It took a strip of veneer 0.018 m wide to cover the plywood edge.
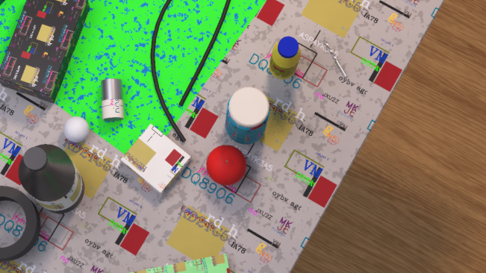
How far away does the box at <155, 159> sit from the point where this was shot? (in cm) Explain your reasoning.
Real span ≈ 8.1 cm
Edges: (135, 141), (176, 176)
Apparent span = √((176 − 135)² + (176 − 141)²) = 54 px
Focal length ≈ 1260 px
Distance = focal length × real span ÷ apparent span = 1260 × 8.1 ÷ 54 = 189.0 cm
